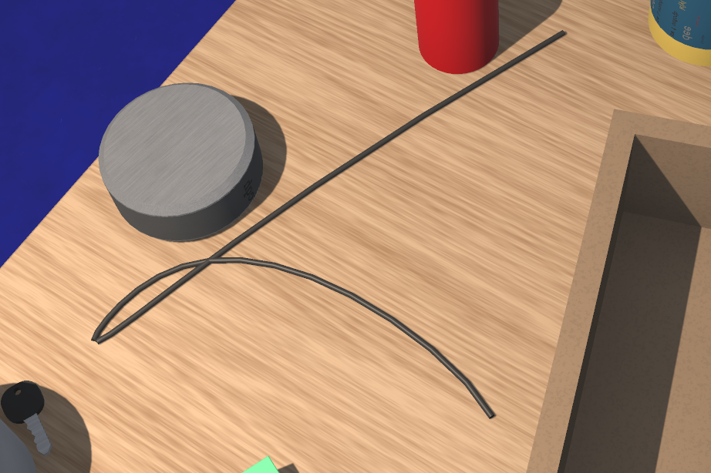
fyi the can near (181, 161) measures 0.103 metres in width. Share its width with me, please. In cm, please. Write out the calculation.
True size ≈ 10.3 cm, as given
No estimate is needed, so the answer is 10.3 cm.
